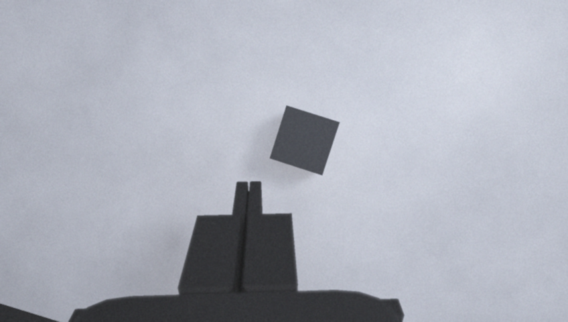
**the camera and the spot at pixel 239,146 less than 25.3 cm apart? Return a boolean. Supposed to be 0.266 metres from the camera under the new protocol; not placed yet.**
true

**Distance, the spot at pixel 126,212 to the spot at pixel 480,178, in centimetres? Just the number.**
22

